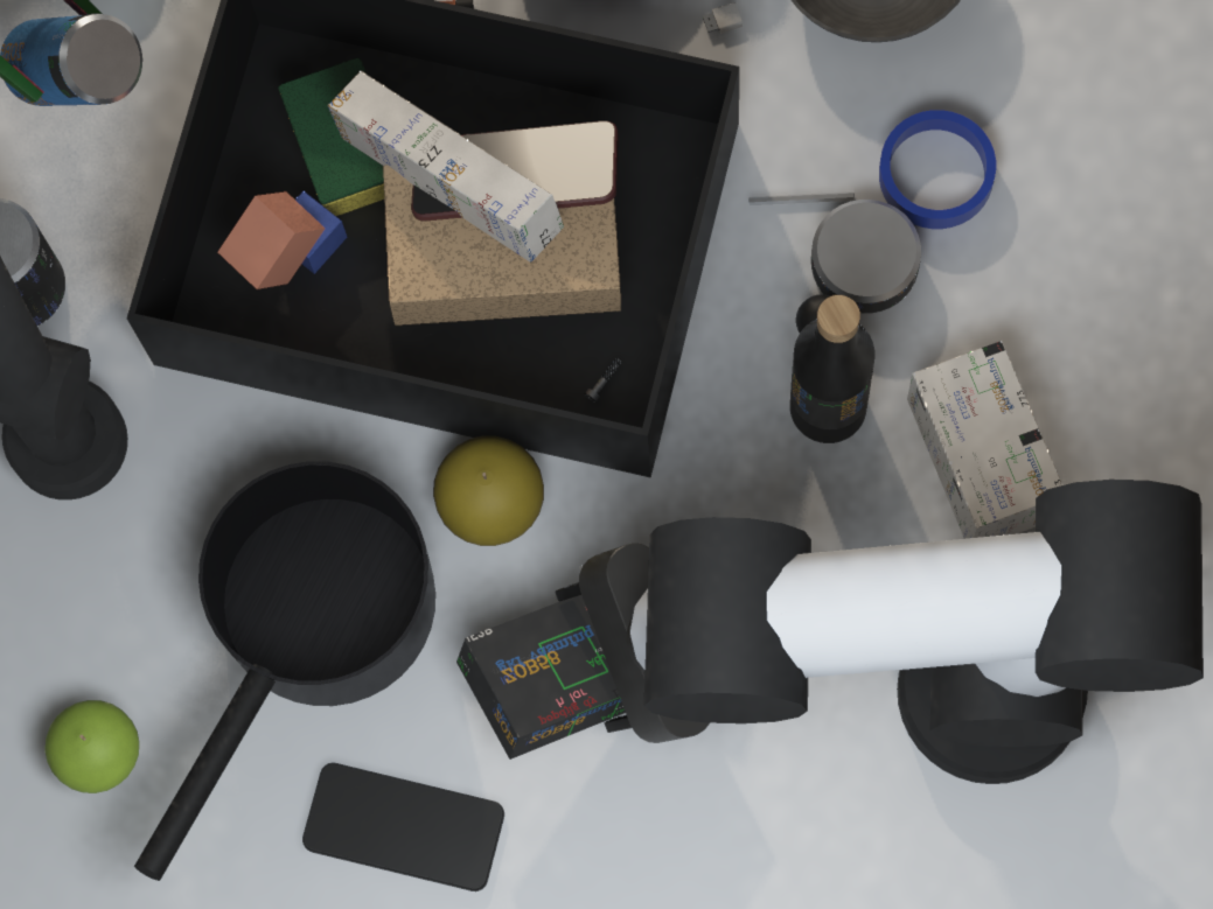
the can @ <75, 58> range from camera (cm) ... 234
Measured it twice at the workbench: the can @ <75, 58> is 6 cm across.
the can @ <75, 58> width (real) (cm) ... 6
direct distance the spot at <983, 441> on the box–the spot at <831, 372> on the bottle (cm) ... 14
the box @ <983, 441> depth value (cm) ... 228
